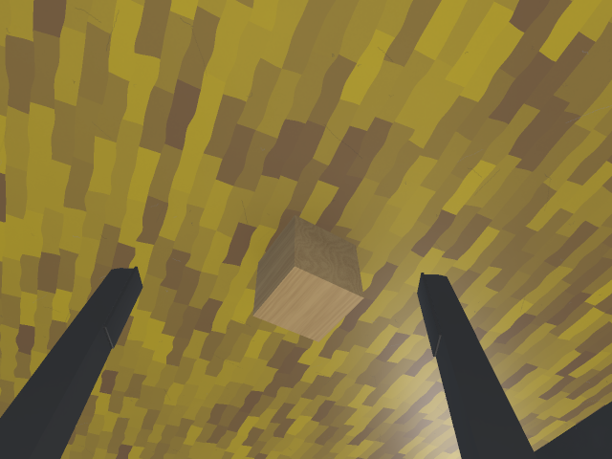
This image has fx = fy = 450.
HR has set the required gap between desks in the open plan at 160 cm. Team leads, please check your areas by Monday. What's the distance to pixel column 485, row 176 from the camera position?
approximately 19.8 cm
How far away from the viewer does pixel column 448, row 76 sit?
approximately 17 cm
